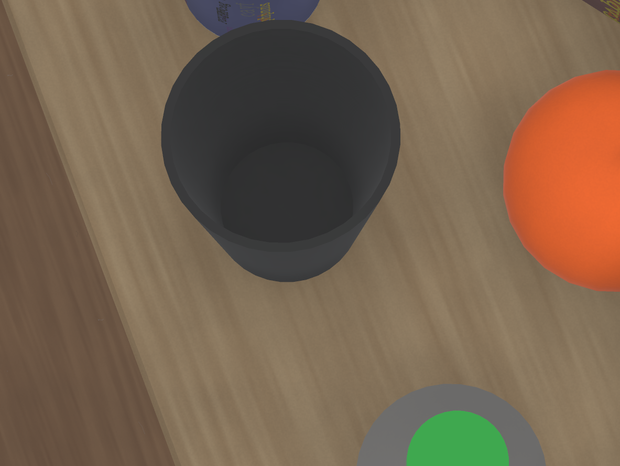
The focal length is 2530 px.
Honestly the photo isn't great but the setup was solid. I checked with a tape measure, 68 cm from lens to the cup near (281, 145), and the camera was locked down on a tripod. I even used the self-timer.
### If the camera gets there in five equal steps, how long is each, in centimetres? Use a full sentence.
It works out to 13.6 centimetres.

